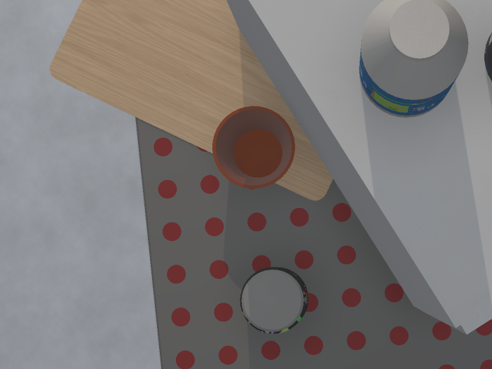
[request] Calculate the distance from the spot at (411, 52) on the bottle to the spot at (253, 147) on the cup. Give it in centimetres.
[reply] Approx. 80.1cm
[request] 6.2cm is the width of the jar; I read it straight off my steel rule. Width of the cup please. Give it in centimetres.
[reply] Approx. 7.5cm
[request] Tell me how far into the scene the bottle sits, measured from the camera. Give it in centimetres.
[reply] Approx. 85.9cm
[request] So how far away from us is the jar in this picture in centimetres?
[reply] Approx. 153cm
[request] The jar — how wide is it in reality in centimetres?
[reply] 6.2cm
